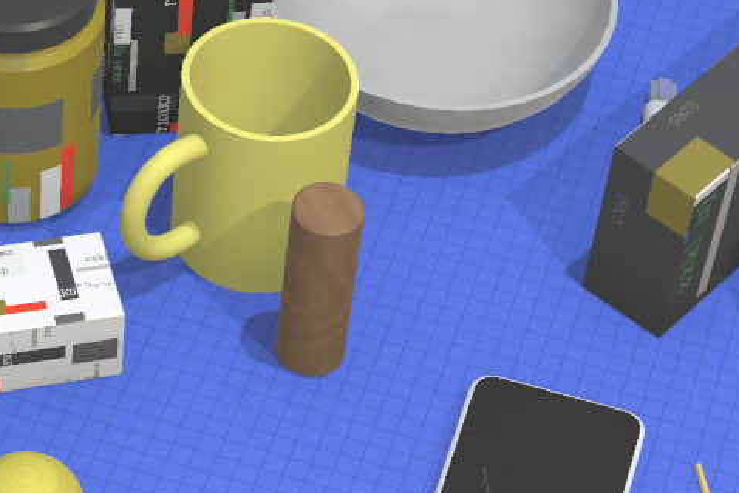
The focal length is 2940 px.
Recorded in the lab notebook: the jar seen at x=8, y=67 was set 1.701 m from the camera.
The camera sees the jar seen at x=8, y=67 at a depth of 1.701 m.
